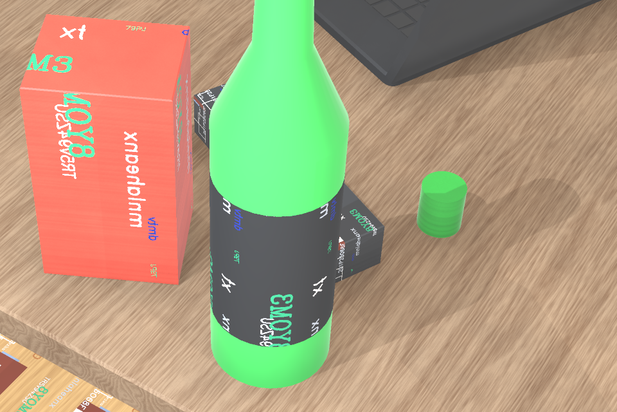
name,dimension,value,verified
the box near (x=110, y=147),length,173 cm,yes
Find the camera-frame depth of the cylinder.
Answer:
909 millimetres or so.
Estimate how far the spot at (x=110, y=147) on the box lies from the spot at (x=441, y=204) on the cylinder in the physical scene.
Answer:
approx 235 millimetres
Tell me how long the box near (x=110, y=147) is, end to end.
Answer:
Roughly 173 millimetres. The 173 cm figure must have the wrong number or unit.
